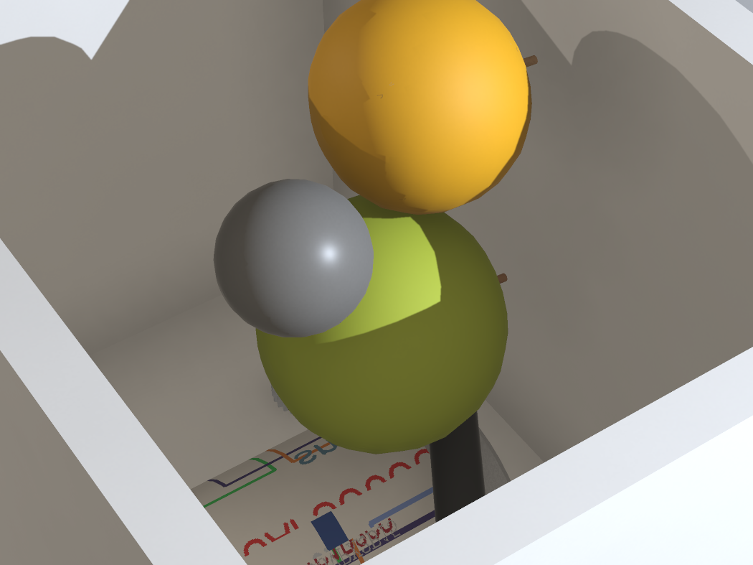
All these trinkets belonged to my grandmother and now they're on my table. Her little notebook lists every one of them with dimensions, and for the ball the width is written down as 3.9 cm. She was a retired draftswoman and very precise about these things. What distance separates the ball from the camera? Measured from the camera, the ball is 43.3 cm away.
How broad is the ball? For the ball, the width is 3.9 cm.
